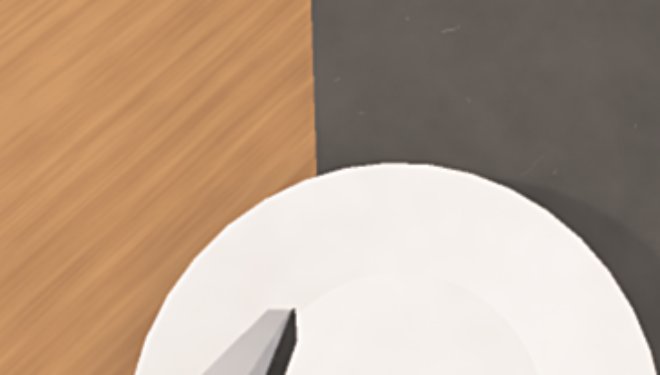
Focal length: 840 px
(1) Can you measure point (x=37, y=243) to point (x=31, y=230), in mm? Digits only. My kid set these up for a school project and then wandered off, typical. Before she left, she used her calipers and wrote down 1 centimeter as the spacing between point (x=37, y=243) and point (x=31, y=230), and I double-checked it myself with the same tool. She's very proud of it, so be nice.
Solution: 10
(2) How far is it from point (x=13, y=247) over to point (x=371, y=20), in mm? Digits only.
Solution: 298
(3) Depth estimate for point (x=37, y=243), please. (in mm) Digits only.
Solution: 596
